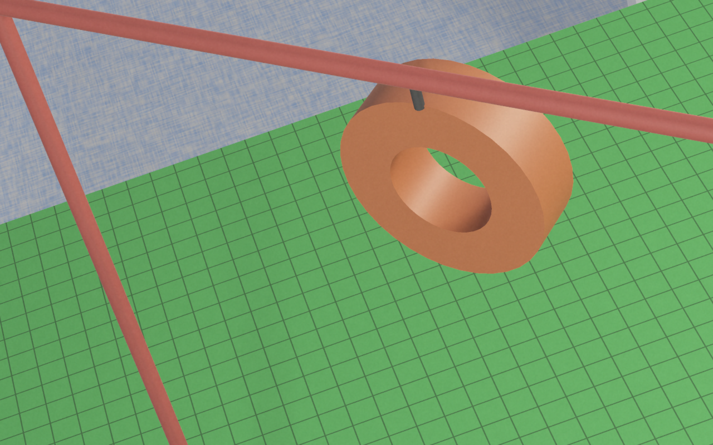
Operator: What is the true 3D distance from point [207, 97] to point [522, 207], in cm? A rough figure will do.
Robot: 212
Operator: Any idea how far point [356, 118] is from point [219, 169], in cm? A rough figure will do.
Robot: 65
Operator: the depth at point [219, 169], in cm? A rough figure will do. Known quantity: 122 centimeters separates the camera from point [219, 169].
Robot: 122
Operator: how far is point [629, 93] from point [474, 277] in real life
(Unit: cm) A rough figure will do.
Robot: 16
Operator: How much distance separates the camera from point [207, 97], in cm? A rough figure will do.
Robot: 267
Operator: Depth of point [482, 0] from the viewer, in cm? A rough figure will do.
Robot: 270
